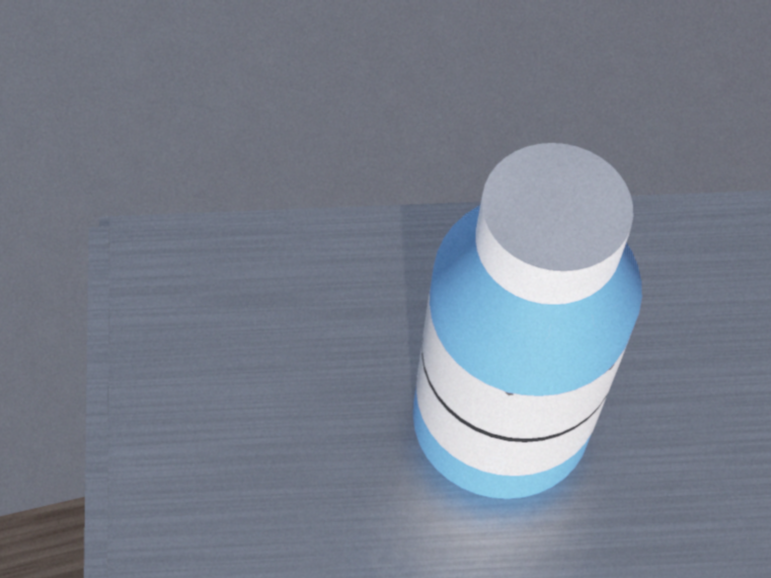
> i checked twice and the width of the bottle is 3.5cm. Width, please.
3.5cm
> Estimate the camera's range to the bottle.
26.3cm
